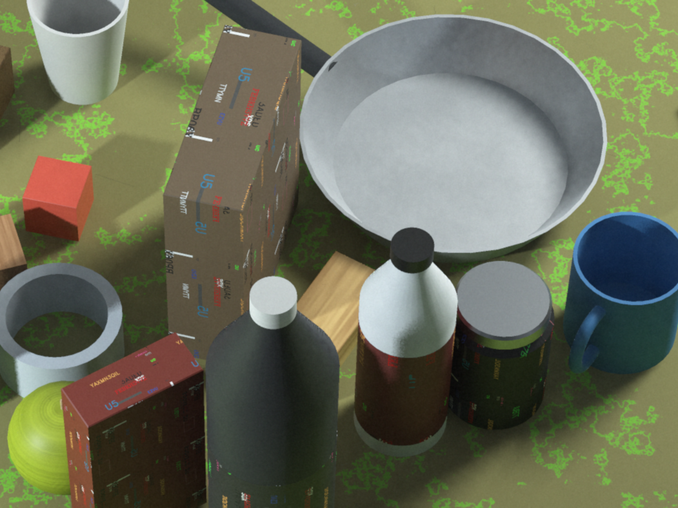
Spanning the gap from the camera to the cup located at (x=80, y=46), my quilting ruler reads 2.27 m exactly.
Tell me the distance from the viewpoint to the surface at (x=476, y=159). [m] about 2.31 m
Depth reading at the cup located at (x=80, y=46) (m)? 2.27 m
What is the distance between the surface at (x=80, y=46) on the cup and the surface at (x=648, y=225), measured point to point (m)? about 0.46 m
